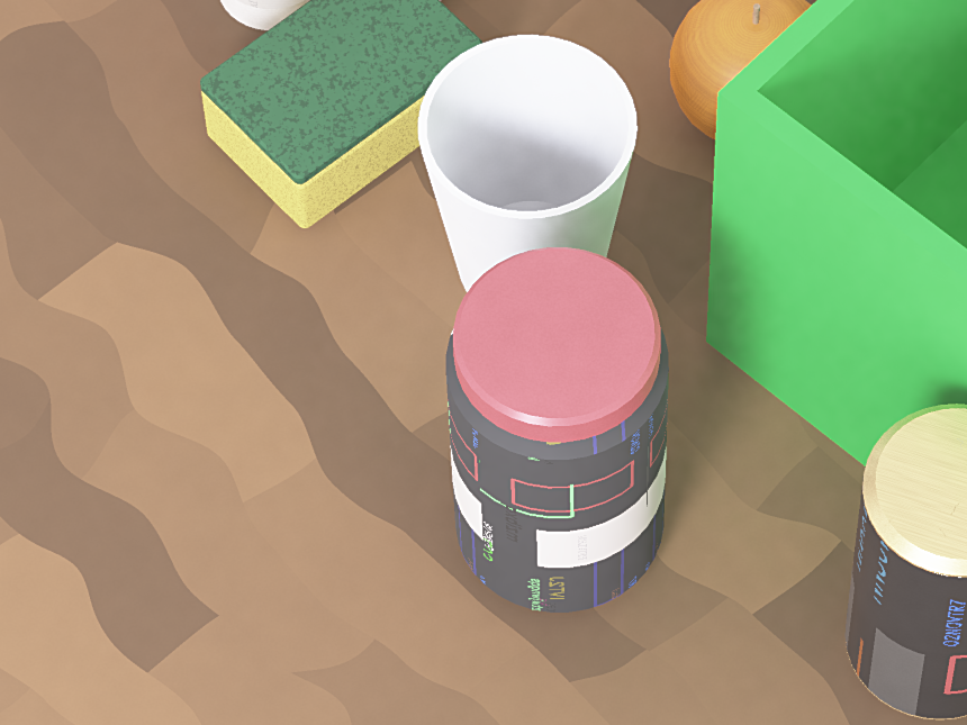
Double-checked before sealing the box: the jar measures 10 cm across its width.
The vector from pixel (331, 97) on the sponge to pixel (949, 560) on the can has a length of 45 cm.
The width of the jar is 10 cm.
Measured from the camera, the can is 187 cm away.
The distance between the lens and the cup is 212 cm.
